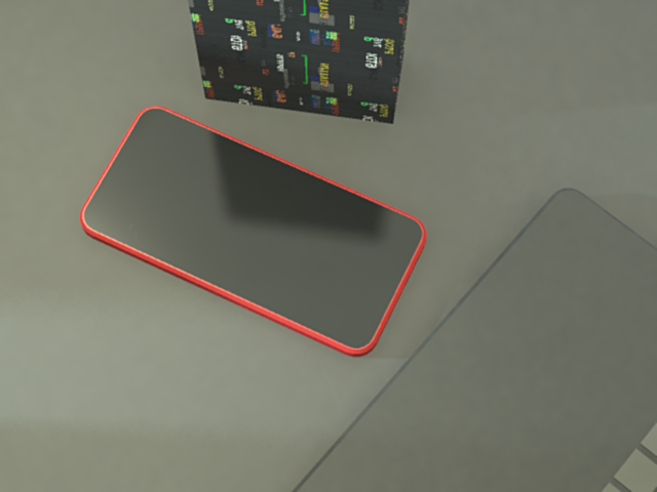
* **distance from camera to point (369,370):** 23.9 in.
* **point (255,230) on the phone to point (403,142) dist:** 3.3 in.
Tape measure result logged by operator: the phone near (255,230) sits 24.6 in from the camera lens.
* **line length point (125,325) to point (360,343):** 4.2 in.
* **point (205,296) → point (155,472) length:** 3.2 in.
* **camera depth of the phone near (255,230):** 24.6 in.
